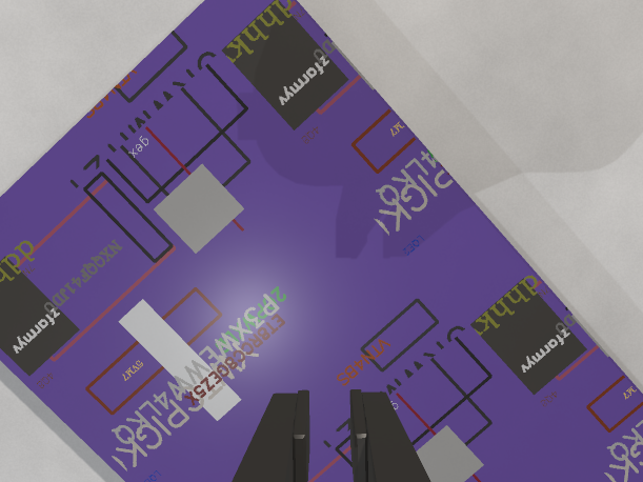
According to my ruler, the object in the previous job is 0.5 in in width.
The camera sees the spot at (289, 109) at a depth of 7.3 in.
